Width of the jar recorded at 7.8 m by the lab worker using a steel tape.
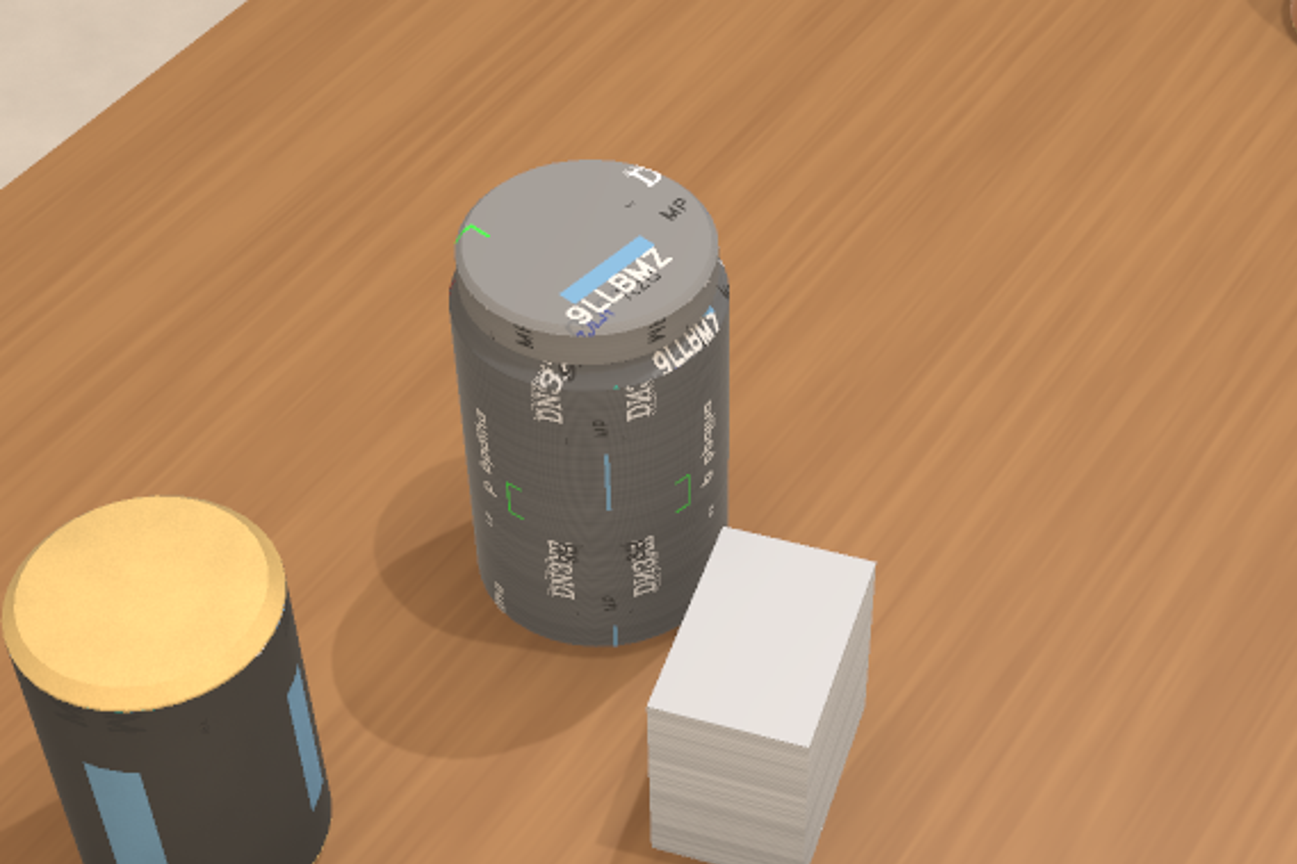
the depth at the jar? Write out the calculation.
7.8 m can't be right, so I'll go by the picture.
True size ≈ 7.8 cm
Opposite edges: (461, 403), (728, 403)
Size in pixels = 728 - 461 = 267 px
Focal length ≈ 2390 px
Depth = focal length · true size / size in pixels = 2390 · 7.8 / 267 = 69.8 cm
